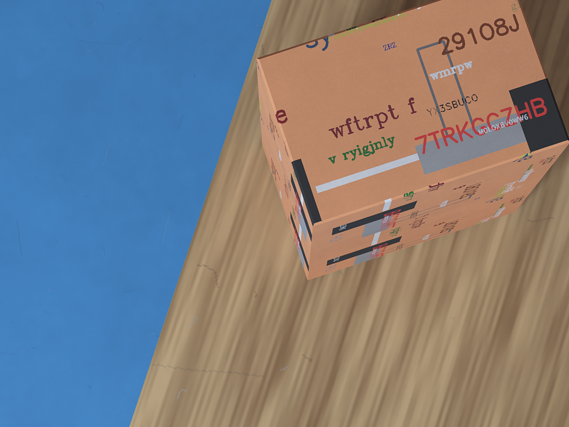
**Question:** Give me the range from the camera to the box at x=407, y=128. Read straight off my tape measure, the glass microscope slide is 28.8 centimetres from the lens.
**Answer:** 67.3 centimetres

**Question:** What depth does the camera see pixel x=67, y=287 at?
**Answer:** 162.6 centimetres

